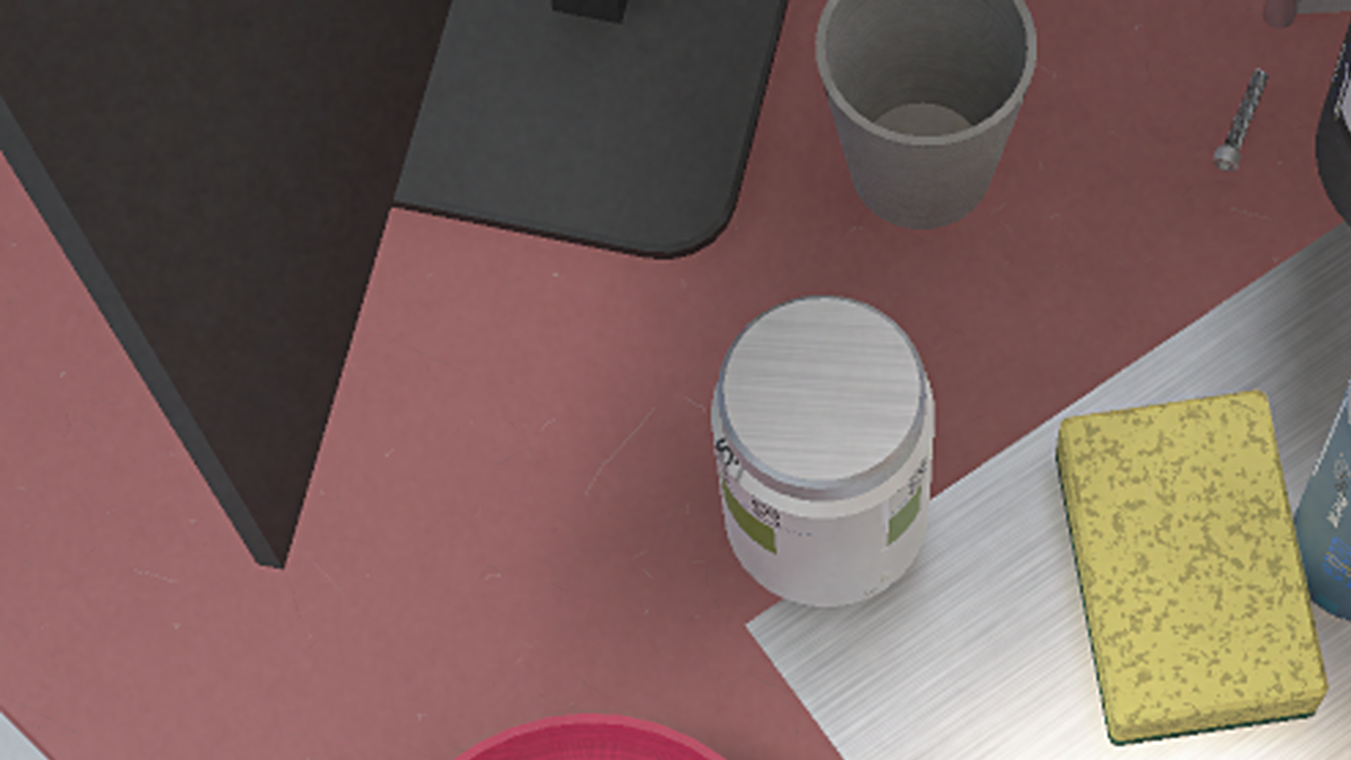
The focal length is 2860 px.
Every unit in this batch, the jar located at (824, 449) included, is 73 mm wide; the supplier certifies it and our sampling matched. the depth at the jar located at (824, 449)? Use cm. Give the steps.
Real span = 7.3 cm, as given
Edge pixels: (717, 451), (931, 451)
Span in the image = 931 - 717 = 214 px
Distance = focal length × real span / span in the image = 2860 × 7.3 / 214 = 97.6 cm
